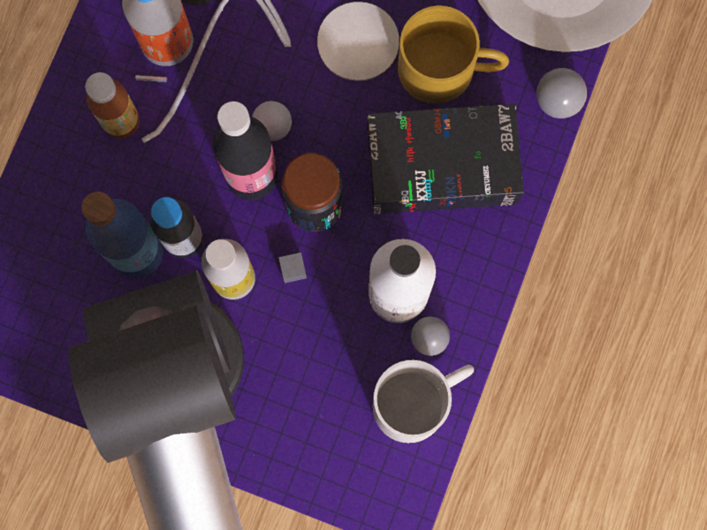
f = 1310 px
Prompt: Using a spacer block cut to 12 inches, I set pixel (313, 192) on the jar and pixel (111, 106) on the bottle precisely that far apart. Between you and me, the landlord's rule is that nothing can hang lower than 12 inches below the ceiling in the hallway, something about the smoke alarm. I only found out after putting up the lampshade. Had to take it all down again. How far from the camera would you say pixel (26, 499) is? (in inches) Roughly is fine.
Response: 112

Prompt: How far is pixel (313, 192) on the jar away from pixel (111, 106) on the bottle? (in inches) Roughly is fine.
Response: 12

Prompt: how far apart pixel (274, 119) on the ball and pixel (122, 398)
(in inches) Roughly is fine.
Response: 25

